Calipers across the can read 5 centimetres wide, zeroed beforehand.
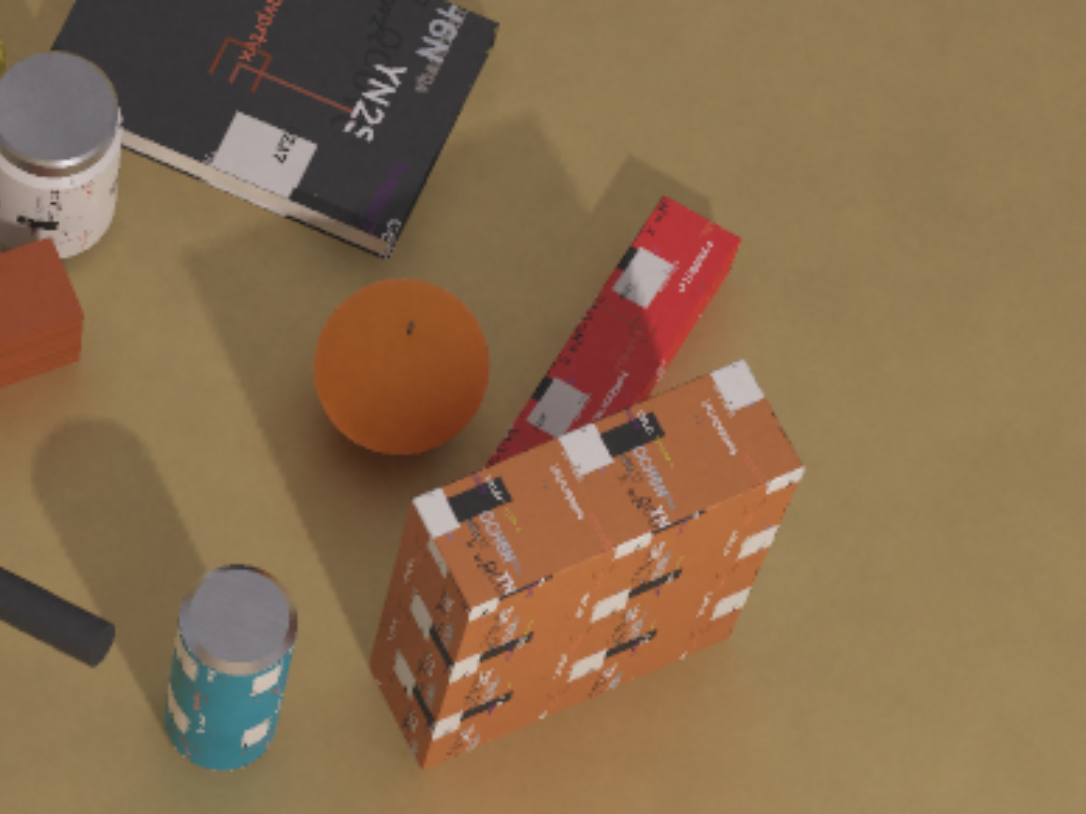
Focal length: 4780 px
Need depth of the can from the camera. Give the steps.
Real span ≈ 5.0 cm (given)
Edge pixels: (175, 658), (286, 676)
Span in the image = √((286 − 175)² + (676 − 658)²) = 112 px
Depth = focal length × real span ÷ span in the image = 4780 × 5.0 ÷ 112 = 213.4 cm
